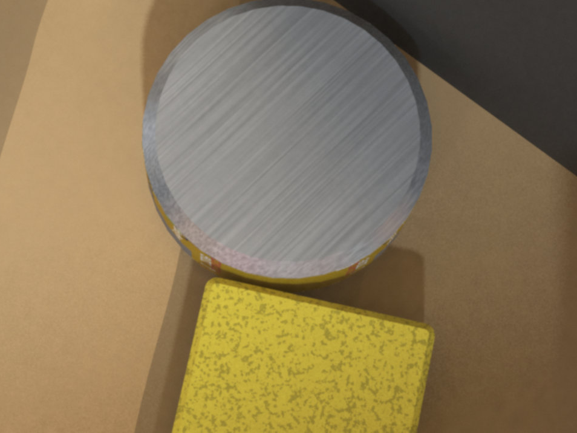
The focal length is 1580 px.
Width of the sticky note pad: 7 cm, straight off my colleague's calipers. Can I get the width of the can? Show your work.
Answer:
Depth ≈ 45.9 cm
Endpoints: (145, 111), (427, 174)
Span in pixels = sqrt((427 - 145)^2 + (174 - 111)^2) = 289 px
Physical span = depth * span in pixels / focal length = 45.9 * 289 / 1580 = 8.4 cm
